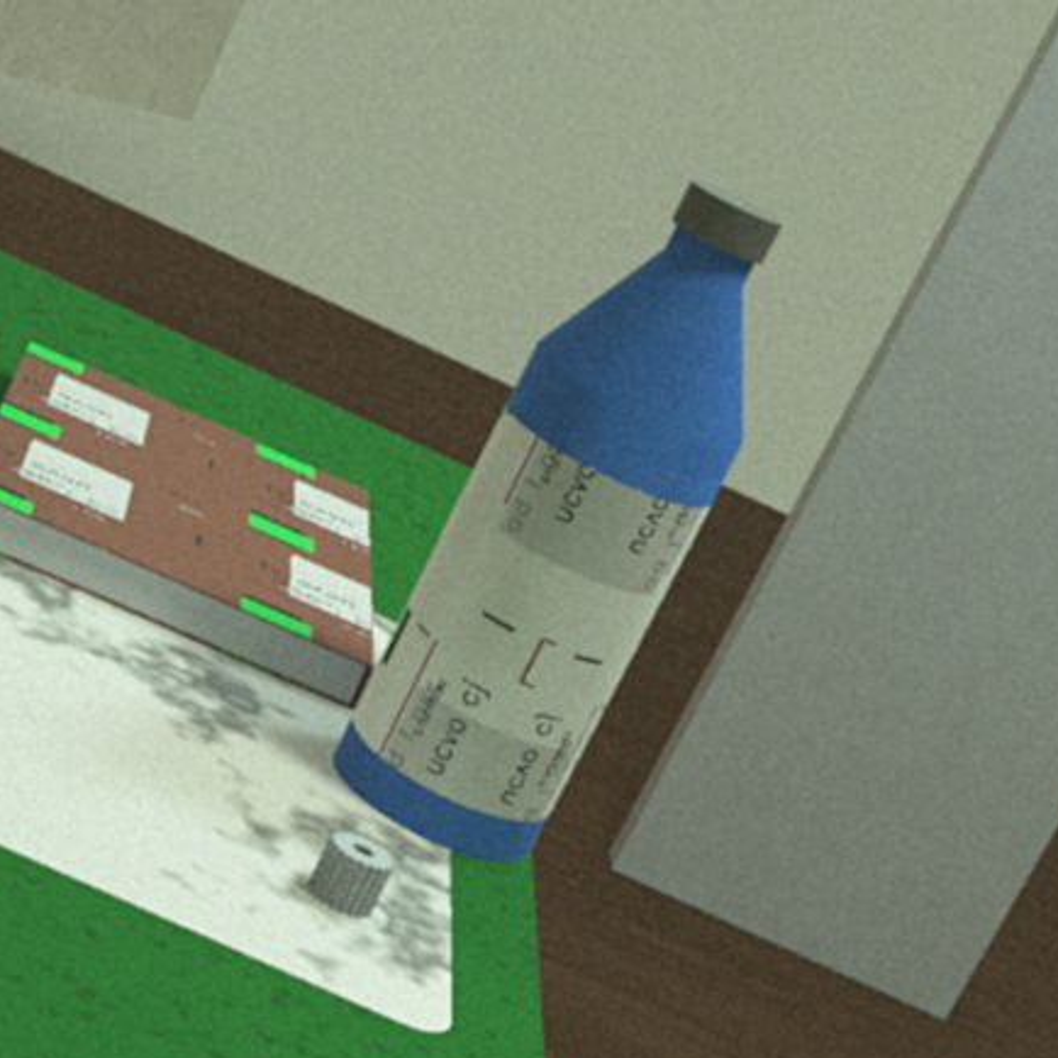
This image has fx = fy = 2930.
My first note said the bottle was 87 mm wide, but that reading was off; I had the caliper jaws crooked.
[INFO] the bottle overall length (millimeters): 213
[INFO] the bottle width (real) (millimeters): 67
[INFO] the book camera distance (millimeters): 1012
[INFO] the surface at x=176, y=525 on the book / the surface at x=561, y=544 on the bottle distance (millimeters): 193
